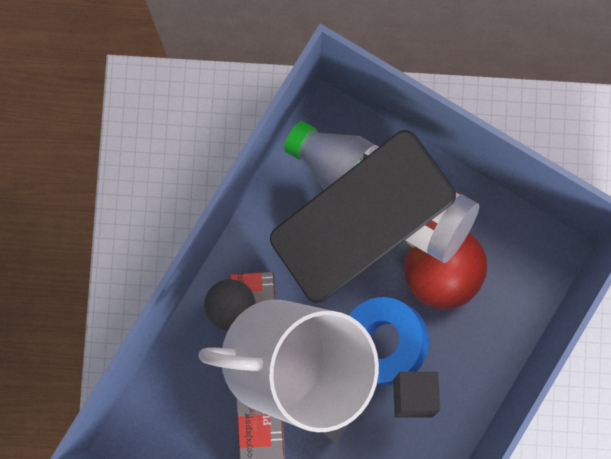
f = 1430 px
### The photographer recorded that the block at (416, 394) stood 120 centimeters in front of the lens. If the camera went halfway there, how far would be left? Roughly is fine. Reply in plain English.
That comes to 60 centimeters.

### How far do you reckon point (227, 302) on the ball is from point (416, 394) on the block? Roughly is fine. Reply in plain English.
I get 18 centimeters.

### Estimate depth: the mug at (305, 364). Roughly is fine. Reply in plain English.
122 centimeters.

